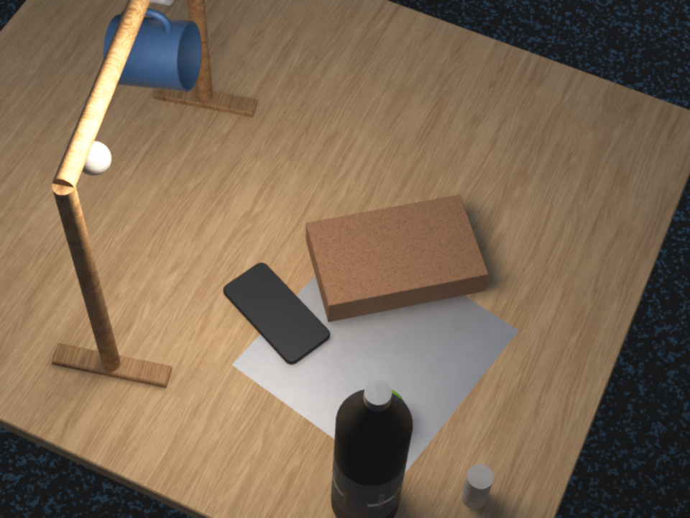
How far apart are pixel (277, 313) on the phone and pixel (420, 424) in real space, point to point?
about 0.25 m
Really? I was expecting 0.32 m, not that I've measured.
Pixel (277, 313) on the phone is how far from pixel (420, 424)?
about 0.25 m
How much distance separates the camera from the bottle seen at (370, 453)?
about 1.39 m
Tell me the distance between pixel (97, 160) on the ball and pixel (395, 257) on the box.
about 0.5 m
